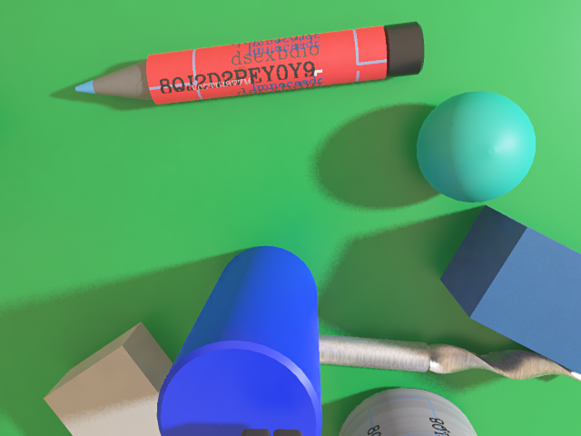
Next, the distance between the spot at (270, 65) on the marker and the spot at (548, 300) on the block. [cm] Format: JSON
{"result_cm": 11.1}
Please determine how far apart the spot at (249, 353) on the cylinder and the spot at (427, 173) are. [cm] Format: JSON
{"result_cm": 9}
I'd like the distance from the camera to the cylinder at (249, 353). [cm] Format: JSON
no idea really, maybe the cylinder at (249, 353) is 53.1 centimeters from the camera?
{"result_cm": 11.9}
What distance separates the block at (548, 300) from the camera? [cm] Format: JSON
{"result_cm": 16.6}
